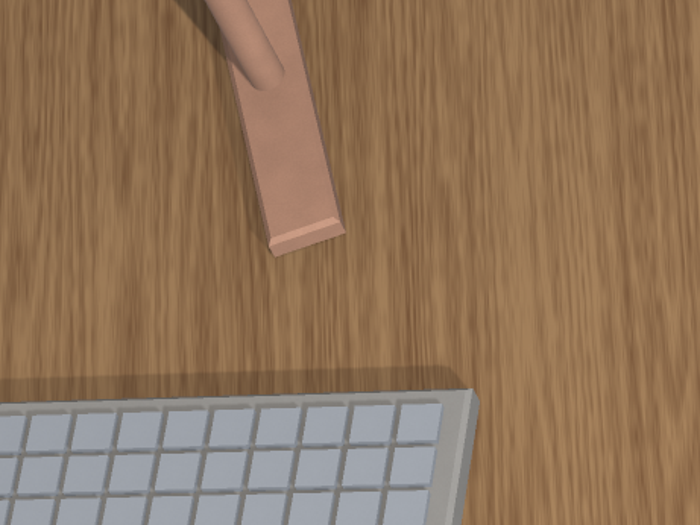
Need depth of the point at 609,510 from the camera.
about 206 cm

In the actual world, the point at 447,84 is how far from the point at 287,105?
about 6 cm

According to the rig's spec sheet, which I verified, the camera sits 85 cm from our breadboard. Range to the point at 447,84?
about 219 cm

